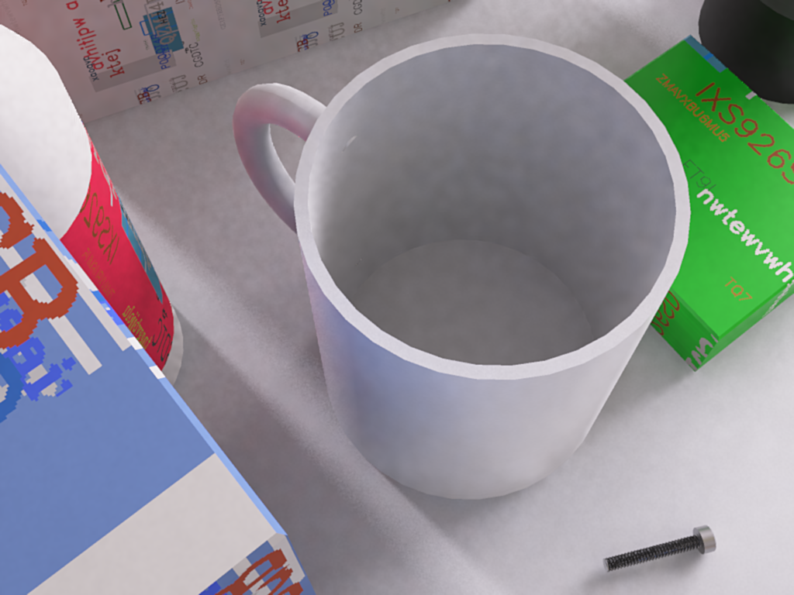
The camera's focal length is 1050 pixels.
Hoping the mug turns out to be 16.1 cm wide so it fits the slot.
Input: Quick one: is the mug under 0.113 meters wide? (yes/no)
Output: Yes
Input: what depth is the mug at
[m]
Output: Around 0.332 meters
